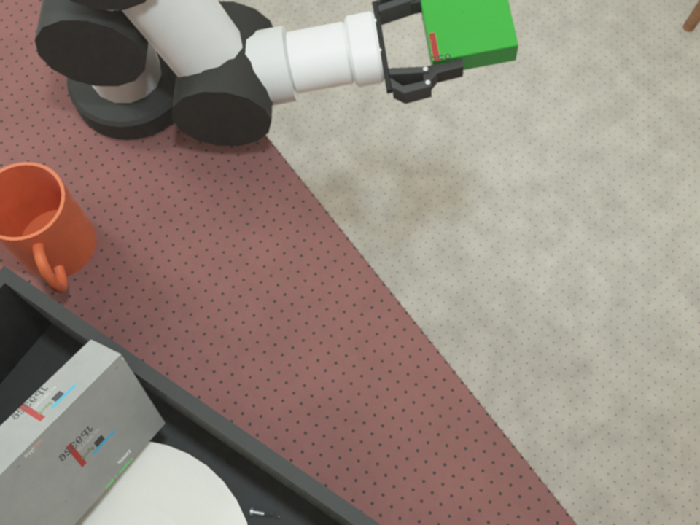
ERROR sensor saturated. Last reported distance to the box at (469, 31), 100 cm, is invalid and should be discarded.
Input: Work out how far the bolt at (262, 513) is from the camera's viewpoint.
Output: approx. 69 cm
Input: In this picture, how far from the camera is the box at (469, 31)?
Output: approx. 75 cm
